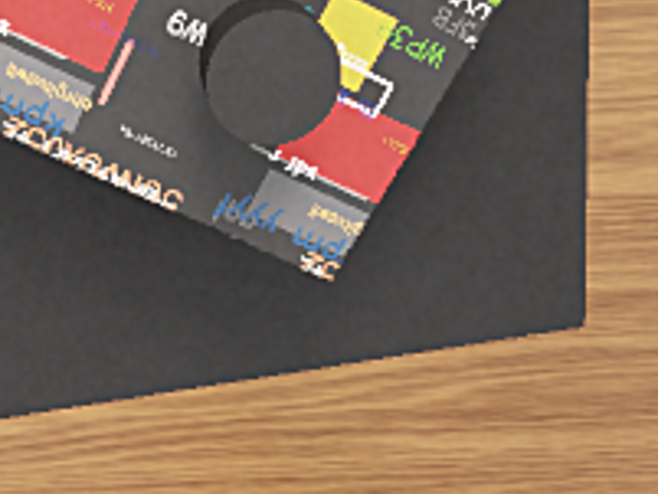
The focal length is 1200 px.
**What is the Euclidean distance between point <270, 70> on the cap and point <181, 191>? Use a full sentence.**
The direct distance between point <270, 70> on the cap and point <181, 191> works out to 5.1 cm.

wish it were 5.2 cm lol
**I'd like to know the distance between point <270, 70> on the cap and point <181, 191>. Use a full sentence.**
In the real scene, point <270, 70> on the cap and point <181, 191> are separated by 5.1 cm, point to point.

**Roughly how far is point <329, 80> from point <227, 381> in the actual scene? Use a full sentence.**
Measured point to point, point <329, 80> and point <227, 381> are 14.3 cm apart.

